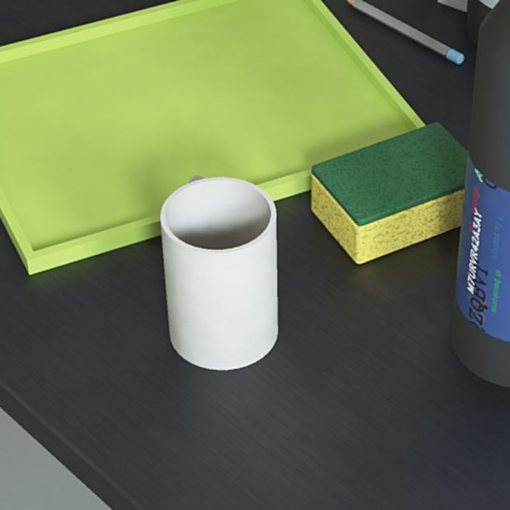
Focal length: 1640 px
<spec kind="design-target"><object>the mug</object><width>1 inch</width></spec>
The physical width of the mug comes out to 3 inches.
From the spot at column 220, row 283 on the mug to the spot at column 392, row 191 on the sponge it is 7 inches.
